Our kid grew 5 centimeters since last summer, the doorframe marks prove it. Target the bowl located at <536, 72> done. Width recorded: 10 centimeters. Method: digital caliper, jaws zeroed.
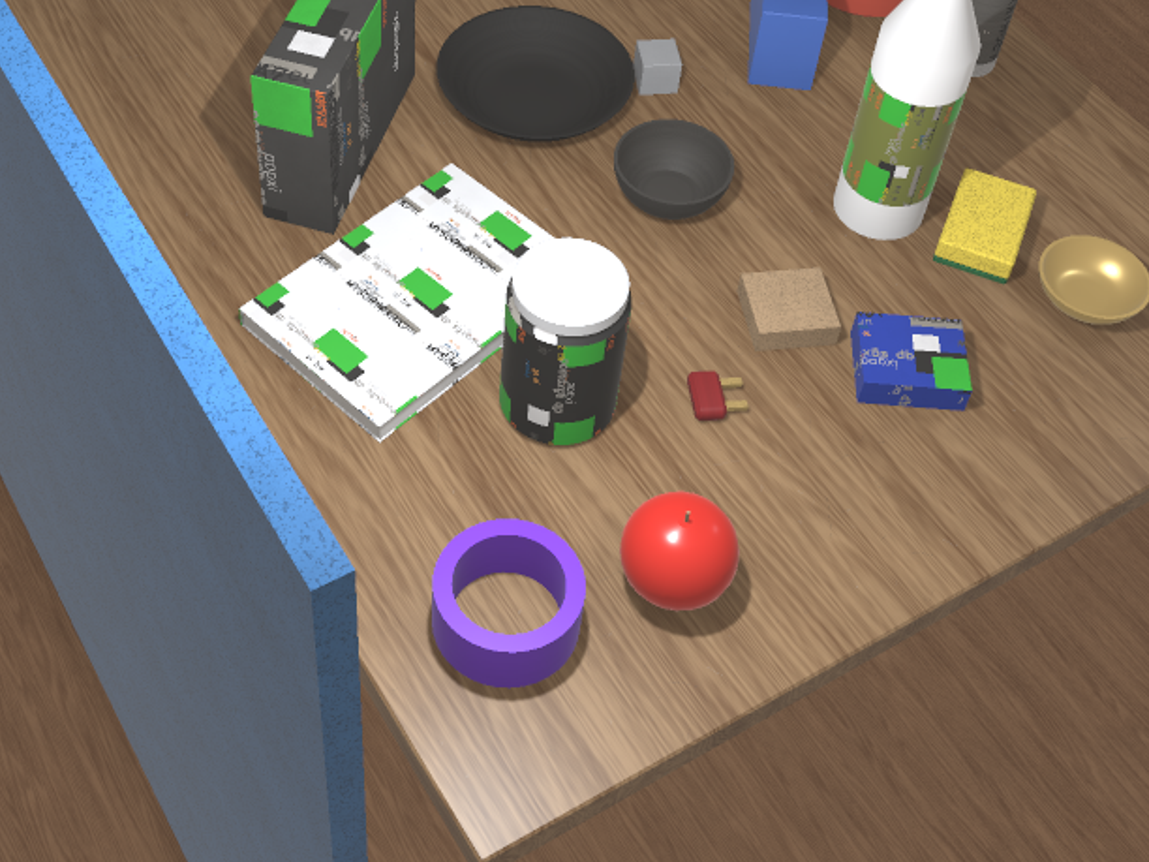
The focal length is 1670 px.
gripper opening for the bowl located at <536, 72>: 10 centimeters
